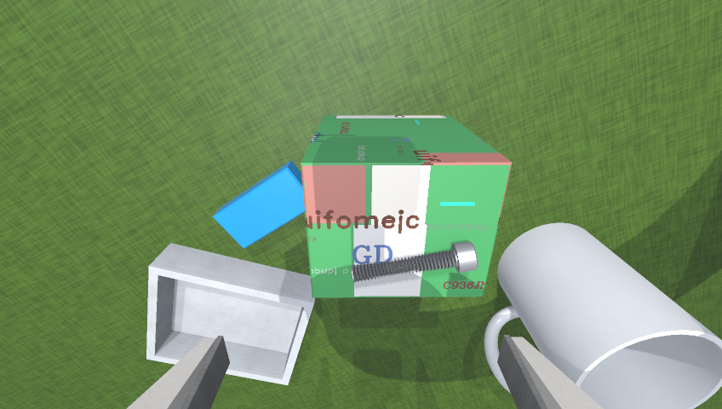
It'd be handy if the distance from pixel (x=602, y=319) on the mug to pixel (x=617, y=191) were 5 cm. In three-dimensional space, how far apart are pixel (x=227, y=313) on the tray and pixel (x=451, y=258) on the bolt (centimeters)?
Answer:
22.8 cm
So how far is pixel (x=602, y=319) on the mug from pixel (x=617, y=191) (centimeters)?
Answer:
11.5 cm
